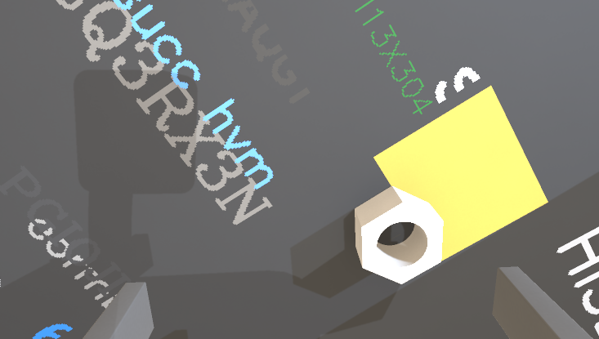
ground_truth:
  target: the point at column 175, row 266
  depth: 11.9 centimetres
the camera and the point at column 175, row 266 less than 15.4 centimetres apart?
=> yes
